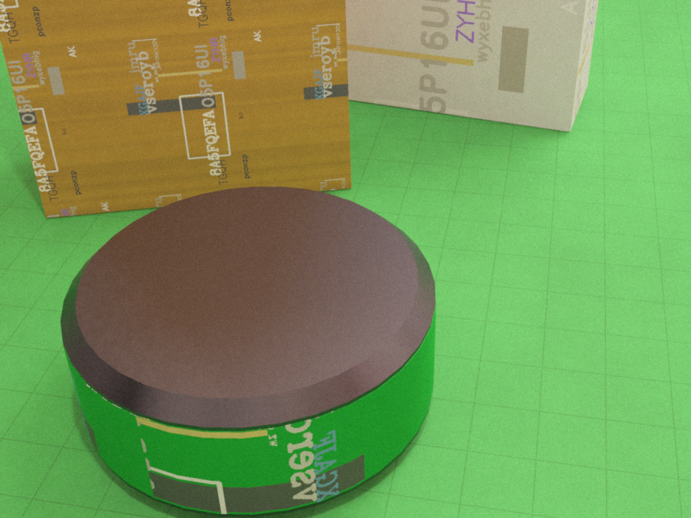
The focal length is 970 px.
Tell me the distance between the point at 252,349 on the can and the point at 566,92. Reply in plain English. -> approx 176 mm
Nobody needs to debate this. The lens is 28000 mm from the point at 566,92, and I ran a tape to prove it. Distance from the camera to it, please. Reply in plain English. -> 28000 mm can't be right. It looks like about 329 mm.
